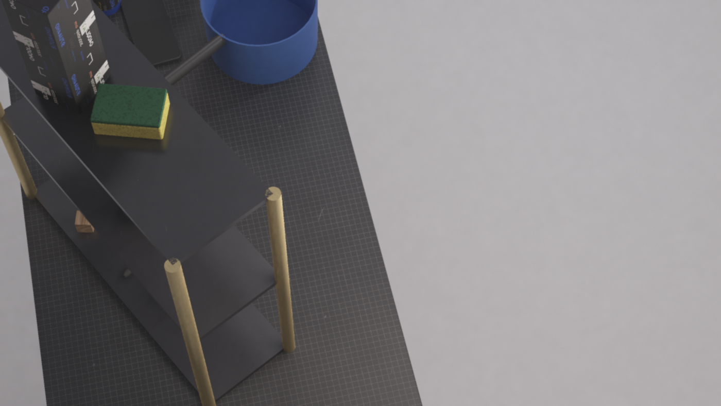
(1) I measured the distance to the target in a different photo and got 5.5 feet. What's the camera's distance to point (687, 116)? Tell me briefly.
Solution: It's roughly 10.6 feet from the lens.
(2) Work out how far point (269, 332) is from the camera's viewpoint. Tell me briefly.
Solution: Close to 6.7 feet.
